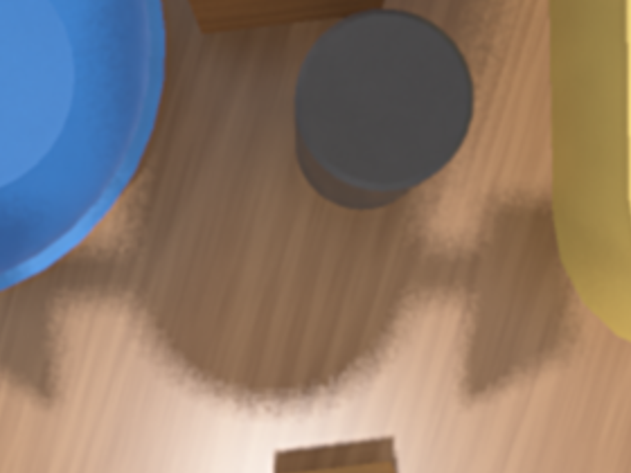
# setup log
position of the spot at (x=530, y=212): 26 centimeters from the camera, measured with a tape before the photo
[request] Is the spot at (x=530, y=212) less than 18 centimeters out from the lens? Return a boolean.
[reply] False
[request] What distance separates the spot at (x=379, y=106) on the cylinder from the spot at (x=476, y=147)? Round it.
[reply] 7 centimeters.
